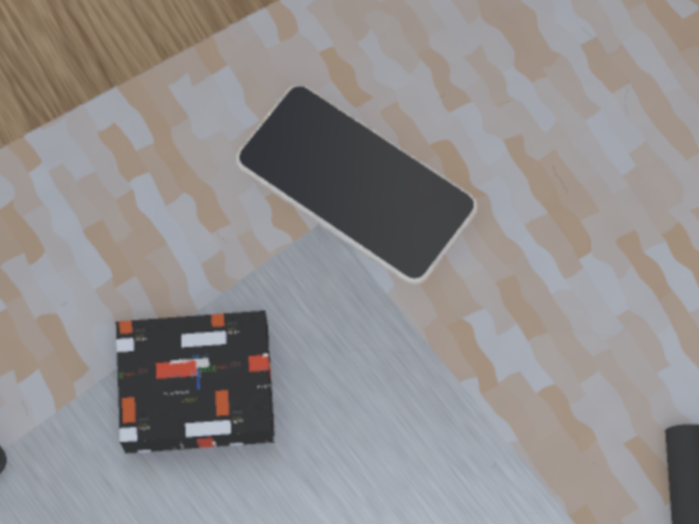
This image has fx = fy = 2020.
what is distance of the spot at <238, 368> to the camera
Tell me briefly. Looks like 119cm.
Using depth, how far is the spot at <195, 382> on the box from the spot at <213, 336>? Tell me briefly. 3cm or so.
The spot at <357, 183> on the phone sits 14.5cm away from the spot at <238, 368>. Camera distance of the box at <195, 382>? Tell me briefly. 119.1cm from the camera.
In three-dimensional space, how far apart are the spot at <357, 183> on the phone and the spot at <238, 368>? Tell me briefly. No need to estimate: it's 14.5cm.
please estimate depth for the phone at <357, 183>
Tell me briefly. The depth is 125.5cm.
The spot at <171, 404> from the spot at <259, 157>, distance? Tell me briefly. It comes to 17.4cm.
